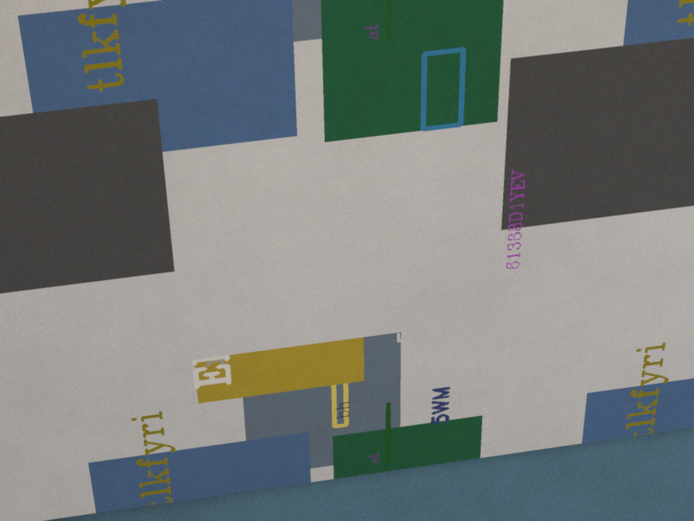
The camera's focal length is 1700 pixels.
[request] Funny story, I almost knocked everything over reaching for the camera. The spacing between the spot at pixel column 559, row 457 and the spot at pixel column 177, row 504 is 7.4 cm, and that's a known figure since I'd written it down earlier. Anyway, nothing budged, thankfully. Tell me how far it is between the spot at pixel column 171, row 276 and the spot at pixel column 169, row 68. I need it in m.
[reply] 0.041 m
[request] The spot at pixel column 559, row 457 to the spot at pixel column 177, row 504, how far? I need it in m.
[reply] 0.074 m
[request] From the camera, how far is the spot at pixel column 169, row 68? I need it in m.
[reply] 0.261 m
